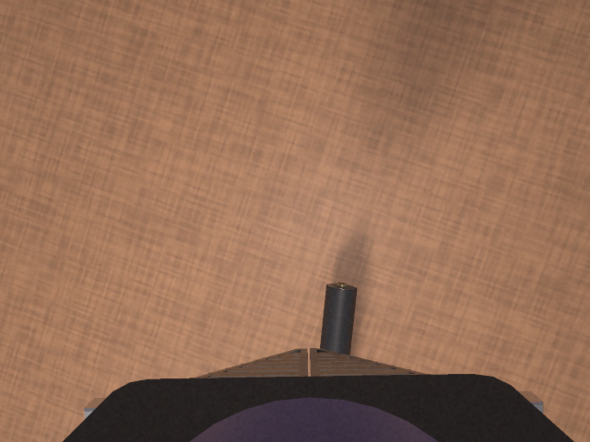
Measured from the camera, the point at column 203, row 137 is 8 in away.
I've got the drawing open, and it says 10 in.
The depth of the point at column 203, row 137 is 10 in.
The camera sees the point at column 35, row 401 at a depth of 11 in.
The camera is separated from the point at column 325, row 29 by 10 in.
